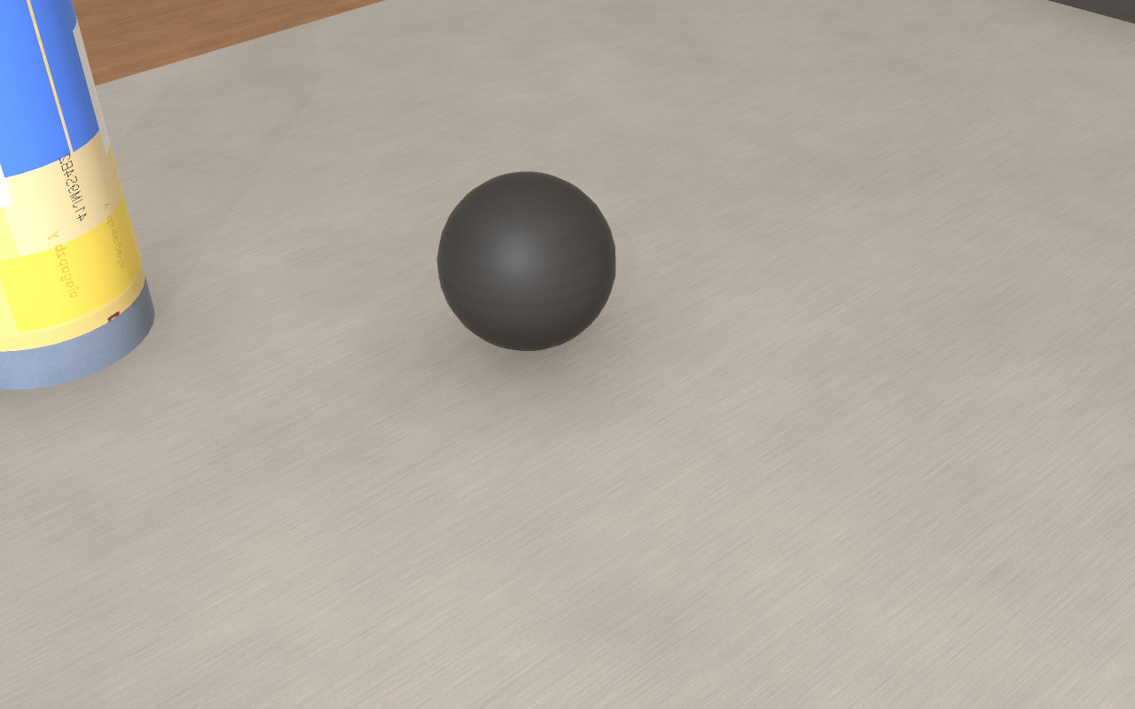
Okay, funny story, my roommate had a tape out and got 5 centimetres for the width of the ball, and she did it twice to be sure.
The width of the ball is 5 centimetres.
